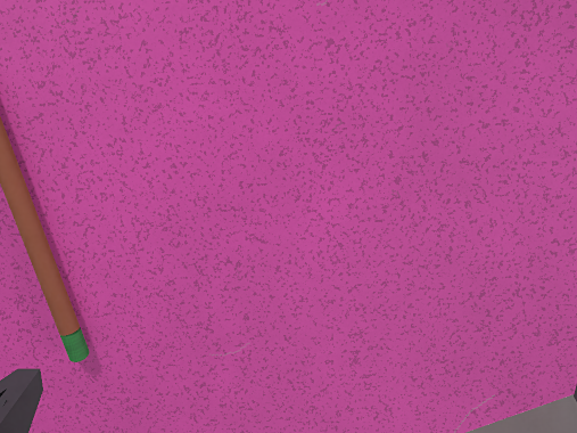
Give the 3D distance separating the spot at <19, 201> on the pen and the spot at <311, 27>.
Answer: The distance is about 4.7 in.
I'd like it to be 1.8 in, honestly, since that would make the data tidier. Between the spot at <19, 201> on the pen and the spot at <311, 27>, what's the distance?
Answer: The distance is about 4.7 in.
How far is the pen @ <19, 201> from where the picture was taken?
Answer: The depth is 8.8 in.
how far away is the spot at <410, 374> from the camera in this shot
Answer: 10.3 in, roughly.
